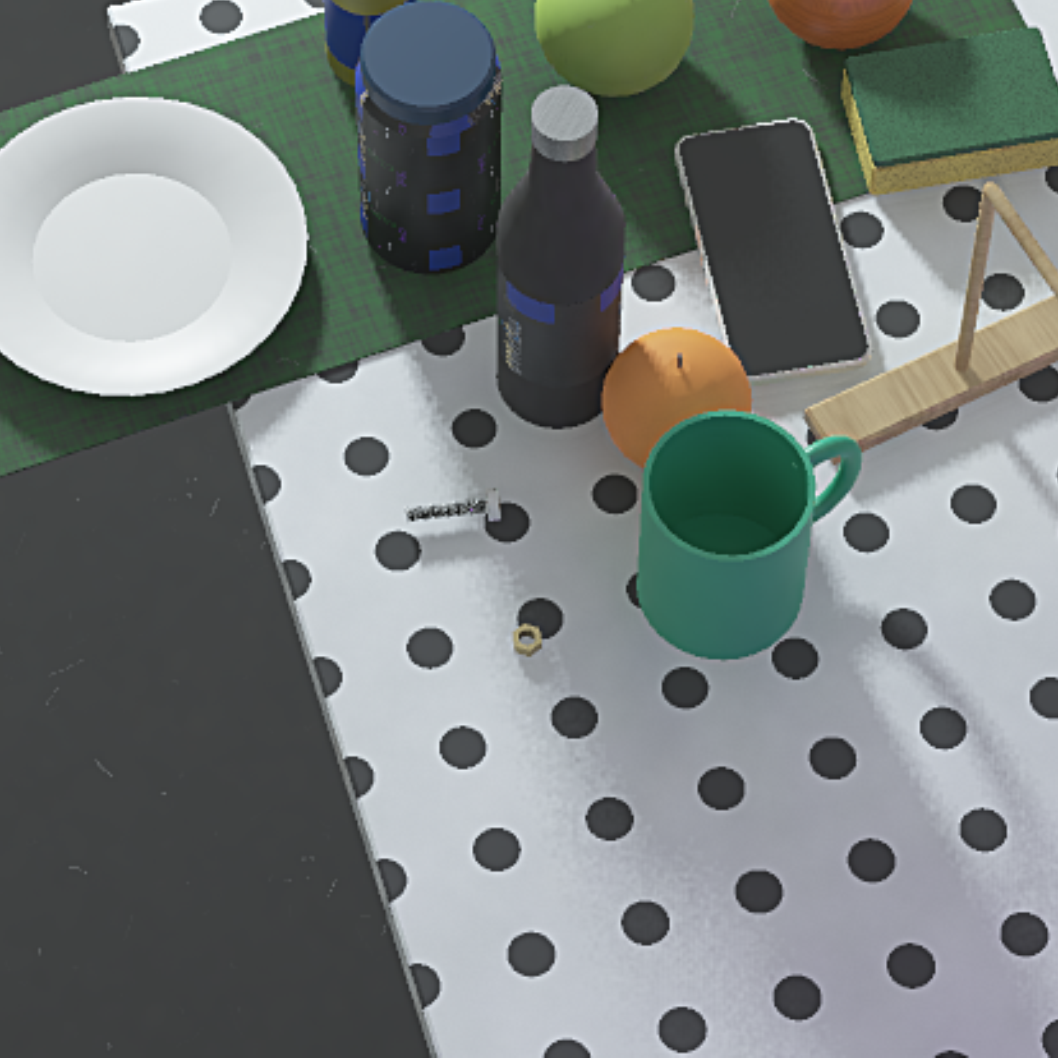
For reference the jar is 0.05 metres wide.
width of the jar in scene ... 0.05 metres
